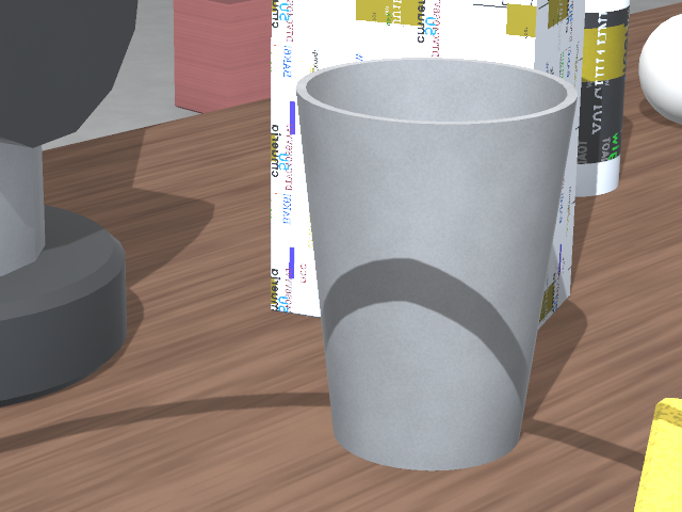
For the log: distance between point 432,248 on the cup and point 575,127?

172 mm

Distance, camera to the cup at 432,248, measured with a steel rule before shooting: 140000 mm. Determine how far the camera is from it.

140000 mm can't be right. It looks like about 551 mm.

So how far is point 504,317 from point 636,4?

3965 mm

